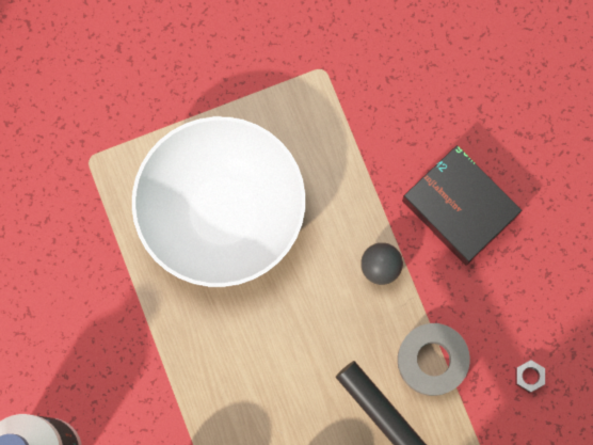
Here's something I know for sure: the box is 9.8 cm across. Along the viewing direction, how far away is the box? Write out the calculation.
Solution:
Actual span ≈ 9.8 cm (your figure)
Endpoints: (427, 171), (494, 238)
Apparent span = √((494 − 427)² + (238 − 171)²) = 95 px
Focal length ≈ 1250 px
Distance from the camera = focal length × actual span / apparent span = 1250 × 9.8 / 95 = 128.9 cm
